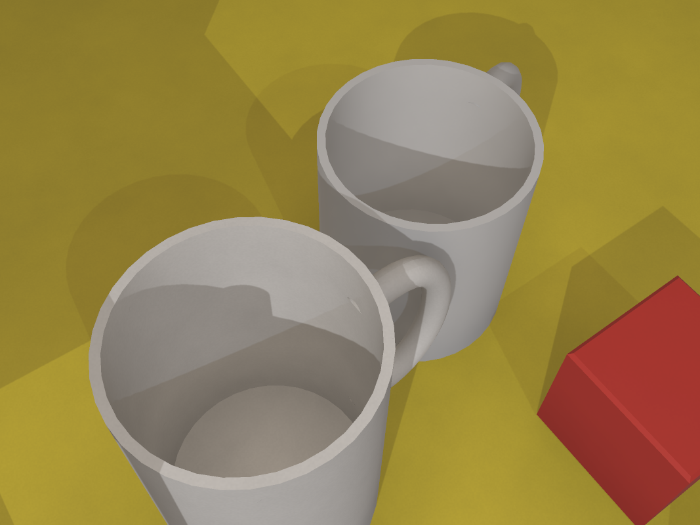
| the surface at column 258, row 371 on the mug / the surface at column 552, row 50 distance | 241 millimeters |
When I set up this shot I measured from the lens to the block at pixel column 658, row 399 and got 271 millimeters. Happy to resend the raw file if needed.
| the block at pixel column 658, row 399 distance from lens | 271 millimeters |
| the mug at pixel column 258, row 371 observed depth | 316 millimeters |
